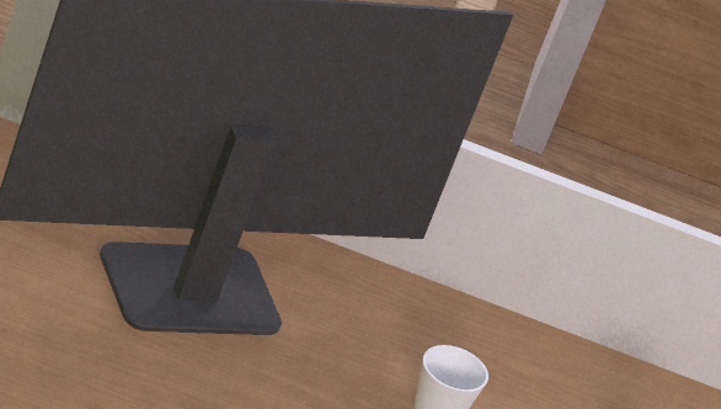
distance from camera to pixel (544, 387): 5.27 meters
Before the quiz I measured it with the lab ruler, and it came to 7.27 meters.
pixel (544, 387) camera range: 7.27 meters
